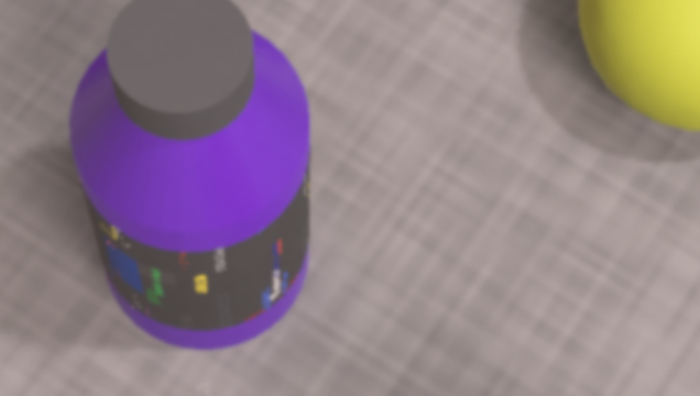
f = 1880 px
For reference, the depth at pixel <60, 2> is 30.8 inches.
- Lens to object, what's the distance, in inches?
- 30.8 inches
